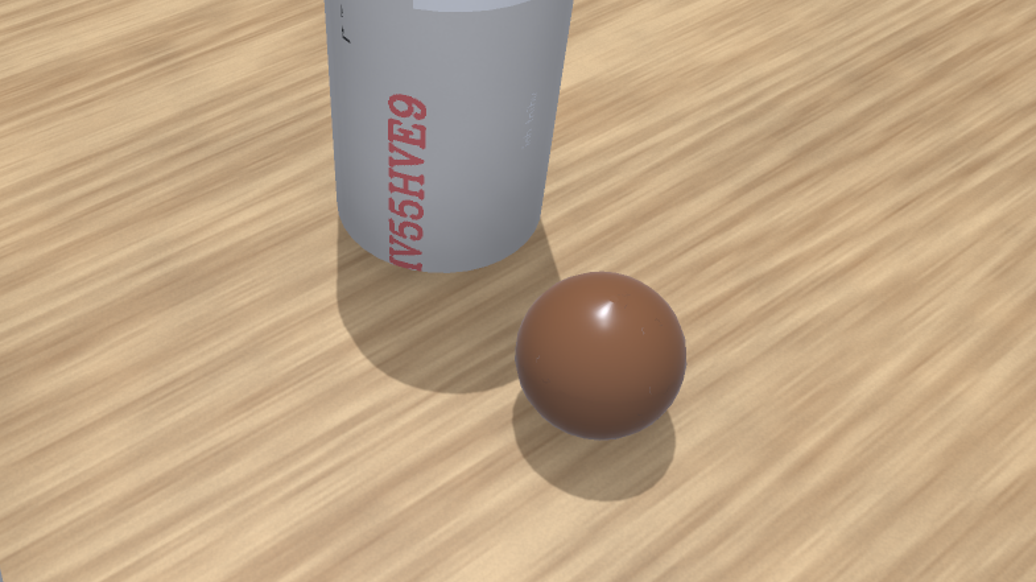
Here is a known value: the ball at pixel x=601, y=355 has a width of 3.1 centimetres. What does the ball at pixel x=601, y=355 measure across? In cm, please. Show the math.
True size = 3.1 cm (your figure)
There's nothing to calculate: the width is 3.1 cm.
